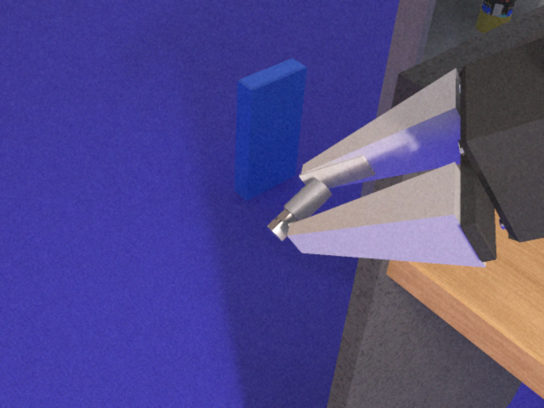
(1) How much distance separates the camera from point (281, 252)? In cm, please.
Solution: 159.5 centimetres
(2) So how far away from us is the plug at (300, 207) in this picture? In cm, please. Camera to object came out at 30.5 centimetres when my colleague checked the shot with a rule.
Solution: 30.5 centimetres
